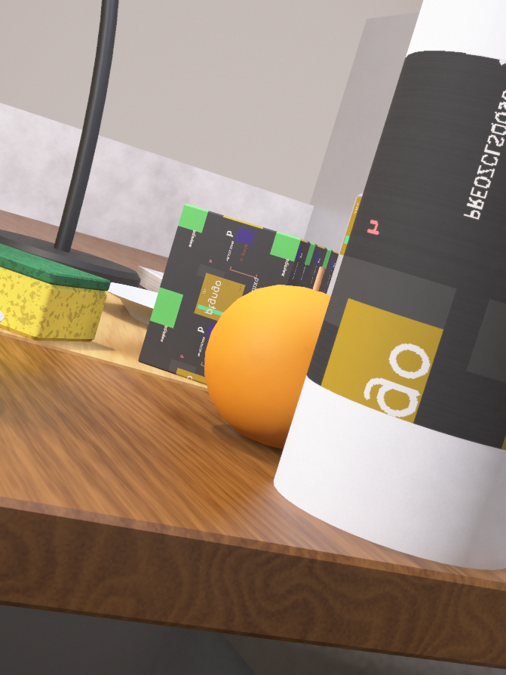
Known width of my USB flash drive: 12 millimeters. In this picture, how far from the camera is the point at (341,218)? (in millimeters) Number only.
1940
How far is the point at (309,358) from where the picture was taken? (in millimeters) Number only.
417
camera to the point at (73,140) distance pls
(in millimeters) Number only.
1848
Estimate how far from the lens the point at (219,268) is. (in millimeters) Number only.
551
